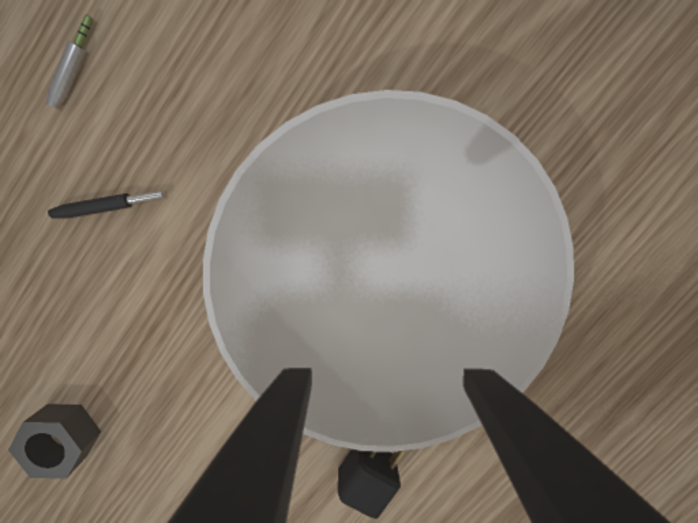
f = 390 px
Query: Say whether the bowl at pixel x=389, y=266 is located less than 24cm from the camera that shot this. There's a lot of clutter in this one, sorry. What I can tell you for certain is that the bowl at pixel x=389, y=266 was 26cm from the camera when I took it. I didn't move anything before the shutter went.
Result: Nope
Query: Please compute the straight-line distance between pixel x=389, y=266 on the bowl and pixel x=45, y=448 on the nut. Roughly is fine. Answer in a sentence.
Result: It comes to 27cm.
